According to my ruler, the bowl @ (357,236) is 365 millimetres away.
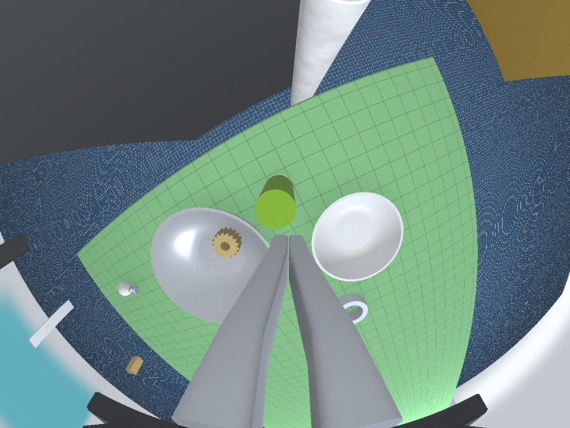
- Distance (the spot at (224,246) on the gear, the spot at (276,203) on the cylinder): 158 millimetres
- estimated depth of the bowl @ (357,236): 365 millimetres
